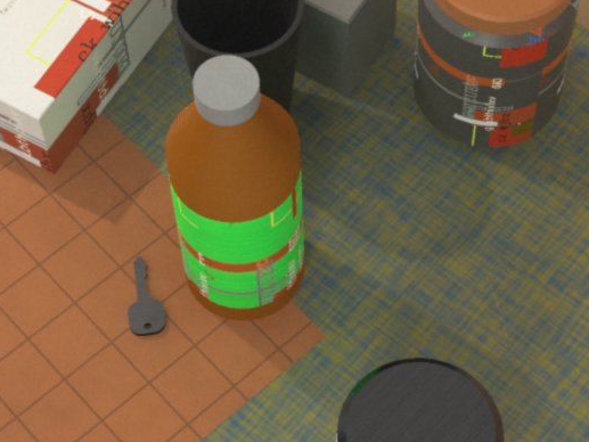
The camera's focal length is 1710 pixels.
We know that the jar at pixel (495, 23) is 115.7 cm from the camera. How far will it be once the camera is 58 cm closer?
57.7 cm
